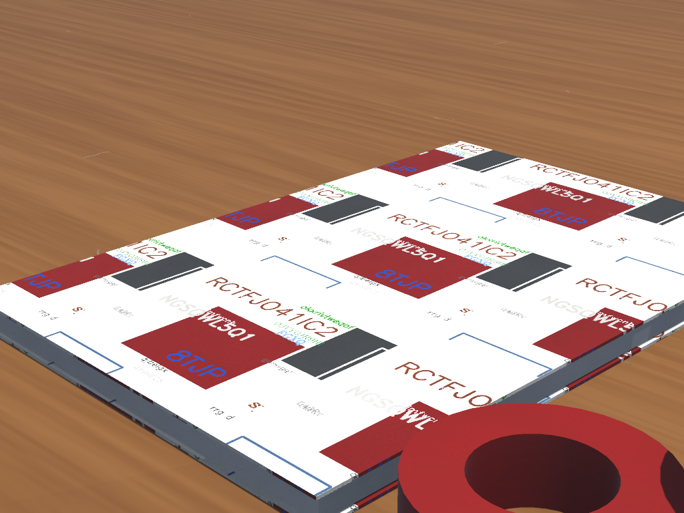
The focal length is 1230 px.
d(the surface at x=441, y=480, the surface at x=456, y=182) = 0.22 metres
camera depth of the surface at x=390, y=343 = 0.33 metres
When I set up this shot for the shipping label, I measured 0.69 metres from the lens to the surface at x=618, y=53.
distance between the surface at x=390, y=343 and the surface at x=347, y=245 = 0.07 metres
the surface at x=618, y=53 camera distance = 0.69 metres
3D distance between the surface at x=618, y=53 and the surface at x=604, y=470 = 0.47 metres
